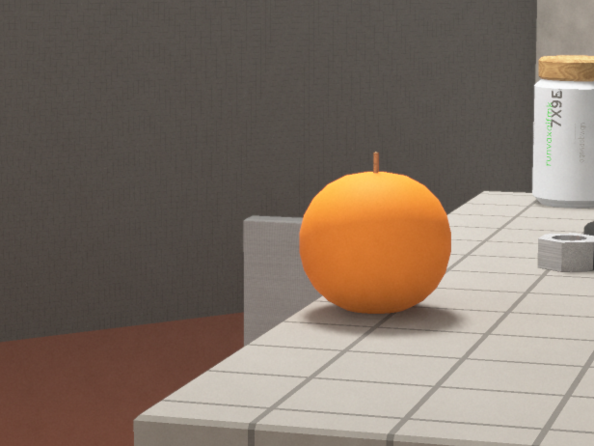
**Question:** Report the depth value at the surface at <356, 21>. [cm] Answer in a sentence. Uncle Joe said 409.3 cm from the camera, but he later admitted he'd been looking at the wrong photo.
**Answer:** Along the camera's viewing axis, the surface at <356, 21> is 486.2 cm out.

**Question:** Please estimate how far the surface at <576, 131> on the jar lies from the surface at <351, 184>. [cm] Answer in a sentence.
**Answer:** The straight-line distance between the surface at <576, 131> on the jar and the surface at <351, 184> is 41.6 cm.

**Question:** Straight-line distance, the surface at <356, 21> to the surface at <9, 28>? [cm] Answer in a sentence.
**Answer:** The direct distance between the surface at <356, 21> and the surface at <9, 28> works out to 99.7 cm.

